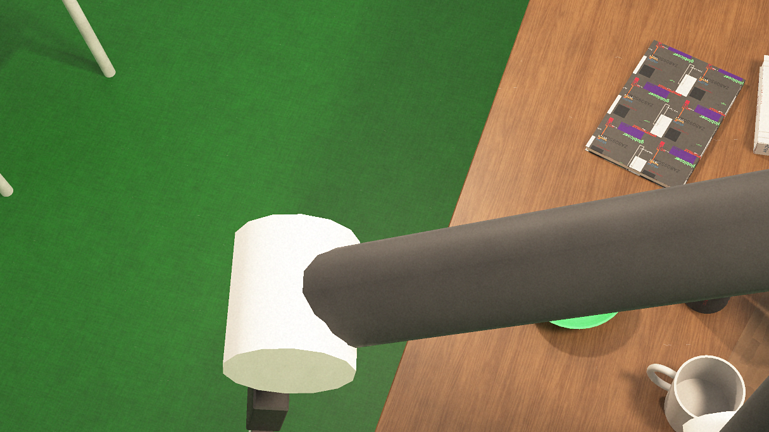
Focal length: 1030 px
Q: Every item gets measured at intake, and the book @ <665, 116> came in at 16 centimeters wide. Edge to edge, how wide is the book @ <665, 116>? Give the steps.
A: Real size ≈ 16.0 cm (from the question)
There's nothing to calculate: the width is 16.0 cm.
